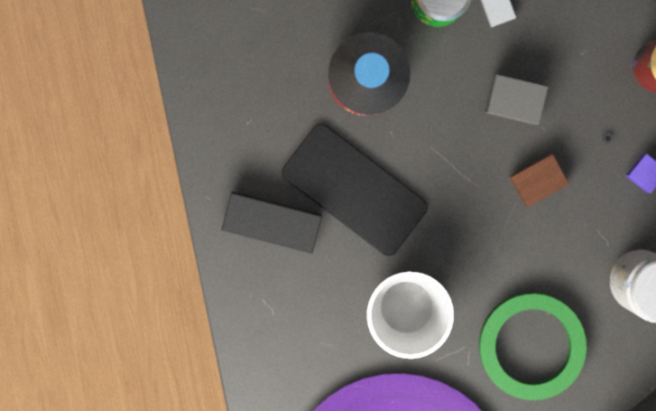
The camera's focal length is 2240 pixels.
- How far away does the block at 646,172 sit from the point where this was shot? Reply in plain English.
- Around 7.3 ft.
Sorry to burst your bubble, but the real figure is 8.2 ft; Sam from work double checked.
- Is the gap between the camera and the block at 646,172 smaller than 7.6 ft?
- No.
